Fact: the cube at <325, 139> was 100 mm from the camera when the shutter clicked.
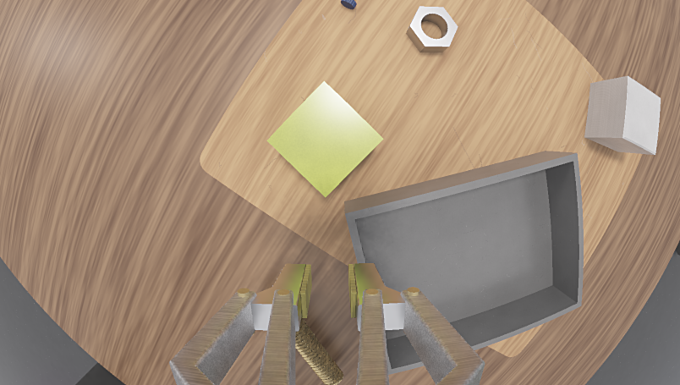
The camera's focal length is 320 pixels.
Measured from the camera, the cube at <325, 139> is 100 mm away.
